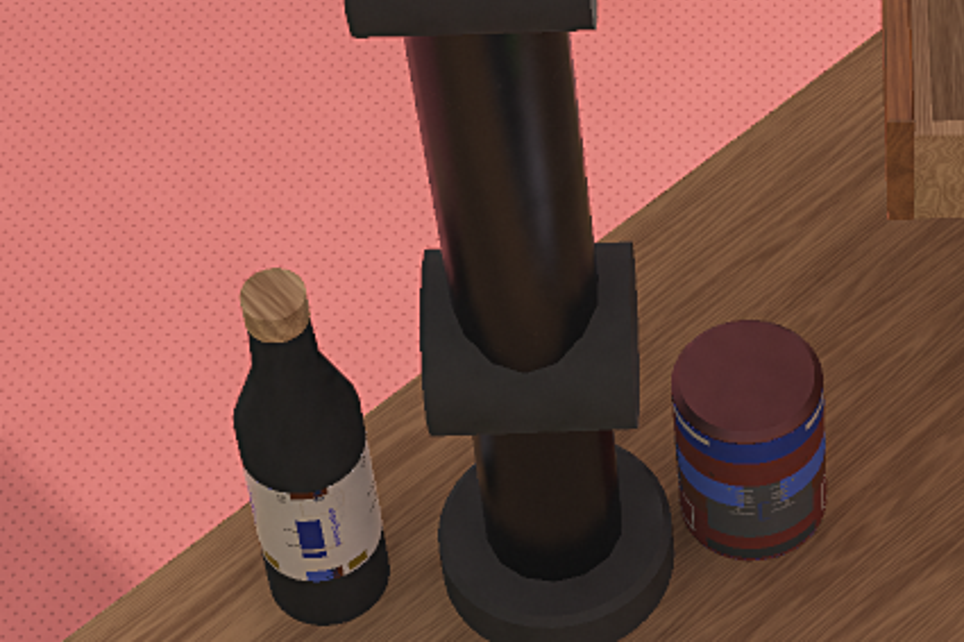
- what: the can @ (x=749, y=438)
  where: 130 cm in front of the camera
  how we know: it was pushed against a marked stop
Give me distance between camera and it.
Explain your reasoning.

Depth ≈ 130.0 cm (as stated)
No estimate is needed, so the answer is 130.0 cm.
